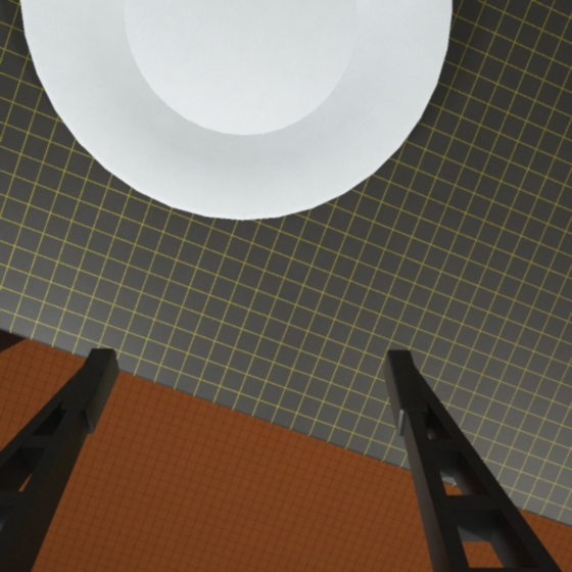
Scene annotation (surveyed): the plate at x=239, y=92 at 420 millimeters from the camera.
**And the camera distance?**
The plate at x=239, y=92 sits 420 millimeters from the camera.

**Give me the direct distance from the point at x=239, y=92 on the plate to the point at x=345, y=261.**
A string stretched from the point at x=239, y=92 on the plate to the point at x=345, y=261 would measure 159 millimeters.

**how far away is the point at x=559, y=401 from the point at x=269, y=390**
Measured point to point, the point at x=269, y=390 and the point at x=559, y=401 are 257 millimeters apart.

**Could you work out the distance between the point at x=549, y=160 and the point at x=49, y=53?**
The straight-line distance between the point at x=549, y=160 and the point at x=49, y=53 is 399 millimeters.

